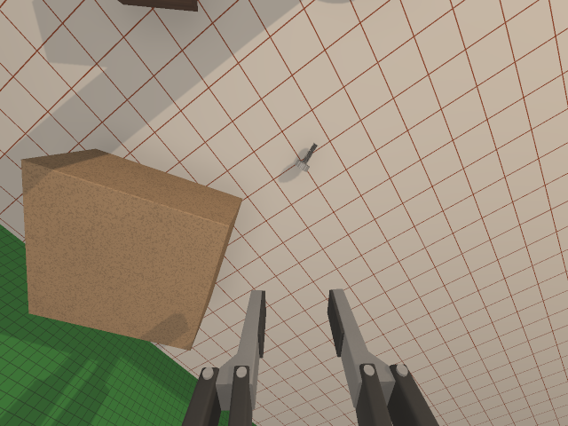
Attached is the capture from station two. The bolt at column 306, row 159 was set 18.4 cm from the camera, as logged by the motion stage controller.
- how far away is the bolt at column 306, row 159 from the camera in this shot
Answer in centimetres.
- 18.4 cm.
